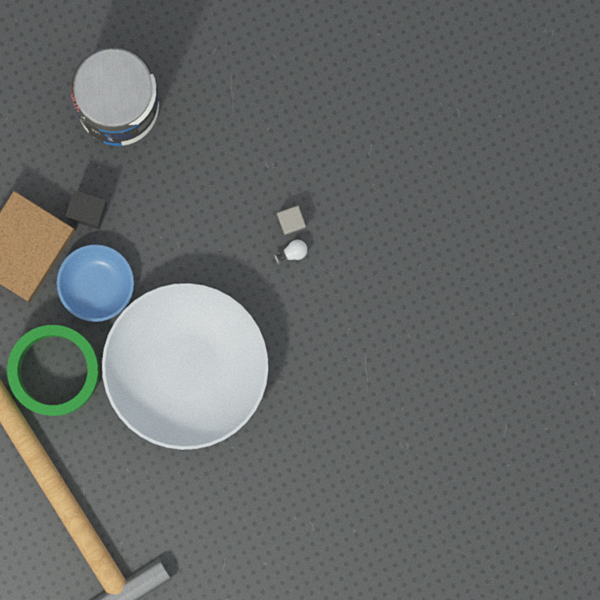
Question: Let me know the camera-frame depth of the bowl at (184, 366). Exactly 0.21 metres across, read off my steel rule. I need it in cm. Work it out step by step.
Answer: True size = 21.0 cm (given)
Edge pixels: (102, 366), (267, 366)
Size in the image = 267 - 102 = 165 px
Focal length: about 2440 px
Depth = focal length * true size / size in the image = 2440 * 21.0 / 165 = 310.5 cm
